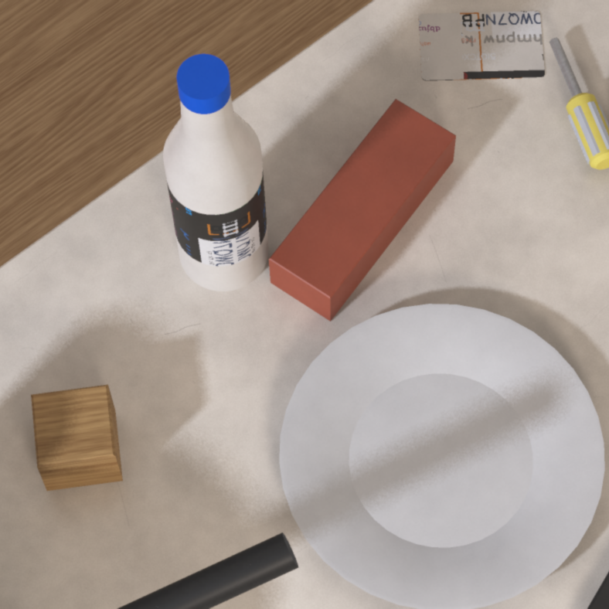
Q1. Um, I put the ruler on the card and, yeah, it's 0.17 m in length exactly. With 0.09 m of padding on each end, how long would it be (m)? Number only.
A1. 0.35

